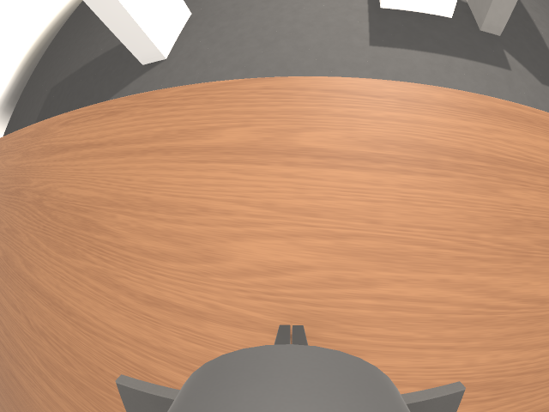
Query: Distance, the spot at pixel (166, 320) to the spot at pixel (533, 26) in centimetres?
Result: 223.1 cm
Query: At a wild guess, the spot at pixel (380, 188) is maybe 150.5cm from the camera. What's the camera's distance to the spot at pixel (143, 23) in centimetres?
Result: 110 cm
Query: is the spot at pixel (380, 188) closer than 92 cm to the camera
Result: yes
